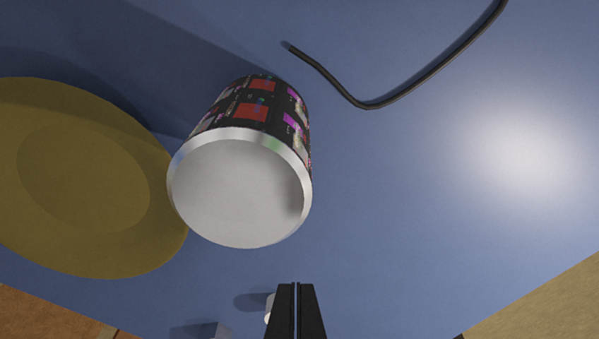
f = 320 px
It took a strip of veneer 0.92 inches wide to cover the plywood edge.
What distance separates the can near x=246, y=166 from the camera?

5.9 inches

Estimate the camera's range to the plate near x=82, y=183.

11.1 inches

